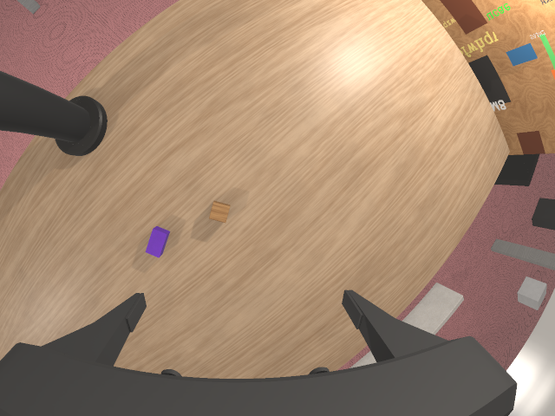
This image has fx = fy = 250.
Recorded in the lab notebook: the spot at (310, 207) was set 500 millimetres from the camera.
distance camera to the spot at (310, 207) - 500 millimetres
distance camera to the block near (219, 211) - 435 millimetres
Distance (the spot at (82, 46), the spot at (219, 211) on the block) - 1972 millimetres
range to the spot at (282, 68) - 461 millimetres
